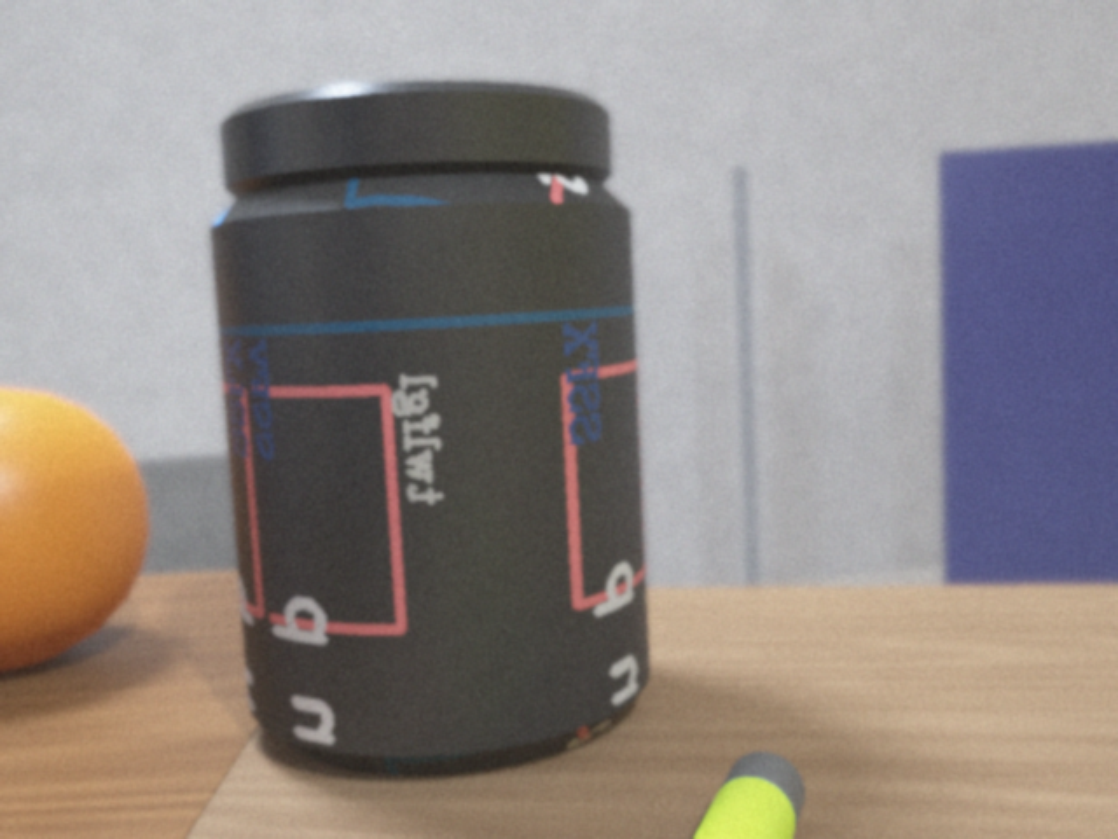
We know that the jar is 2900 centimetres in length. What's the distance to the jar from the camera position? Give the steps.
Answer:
2900 centimetres can't be right, so I'll go by the picture.
Actual size ≈ 11.4 cm
Opposite edges: (414, 80), (443, 773)
Size in pixels = √((443 − 414)² + (773 − 80)²) = 694 px
Focal length ≈ 1140 px
Distance from the camera = focal length × actual size ÷ size in pixels = 1140 × 11.4 ÷ 694 = 18.7 cm
